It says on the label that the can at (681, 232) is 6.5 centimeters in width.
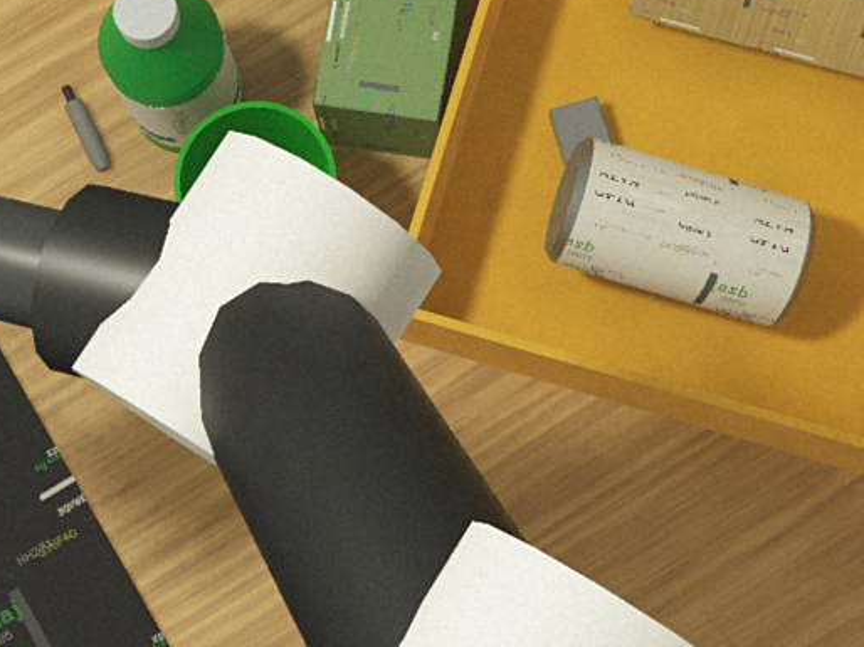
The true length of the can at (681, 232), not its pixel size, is 12.8 centimeters.
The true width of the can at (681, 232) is 6.5 centimeters.
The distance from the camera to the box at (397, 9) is 101.3 centimeters.
